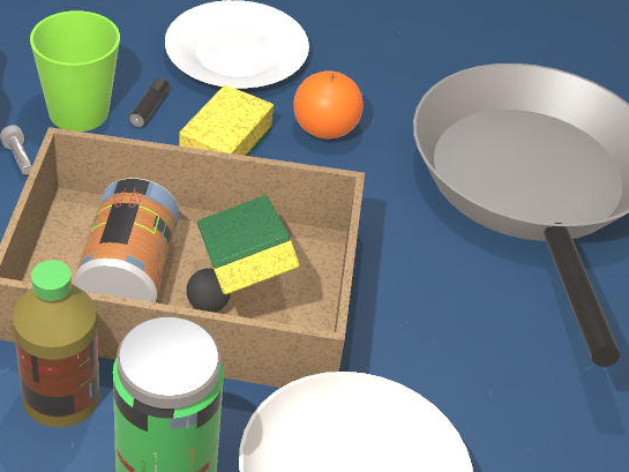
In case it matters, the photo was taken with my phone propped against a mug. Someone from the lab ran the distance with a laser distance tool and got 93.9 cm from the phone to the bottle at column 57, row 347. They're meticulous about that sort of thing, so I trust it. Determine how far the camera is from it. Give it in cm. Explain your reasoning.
Distance from the camera = 93.9 cm, as given
So the depth is 93.9 cm.
